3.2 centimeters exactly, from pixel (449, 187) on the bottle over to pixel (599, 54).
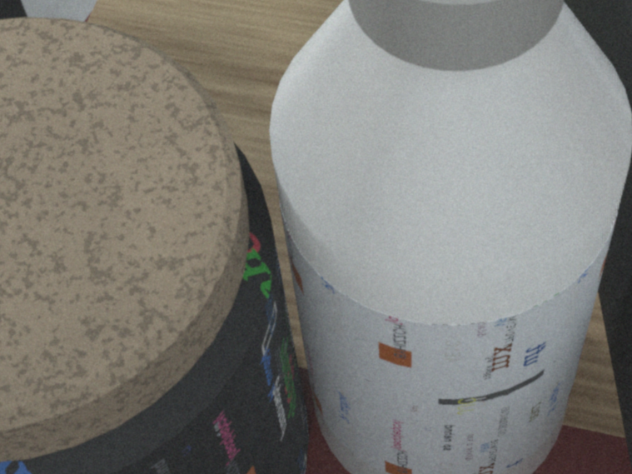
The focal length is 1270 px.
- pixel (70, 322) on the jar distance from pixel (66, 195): 2 centimeters
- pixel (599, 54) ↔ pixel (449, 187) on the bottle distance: 3.2 centimeters
